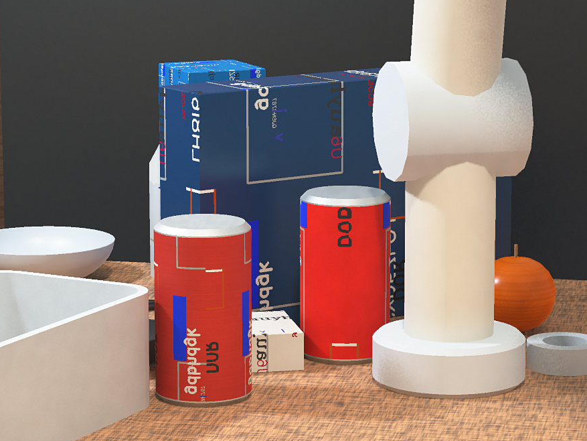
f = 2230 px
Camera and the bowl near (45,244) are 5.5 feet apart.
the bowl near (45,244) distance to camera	5.5 feet.
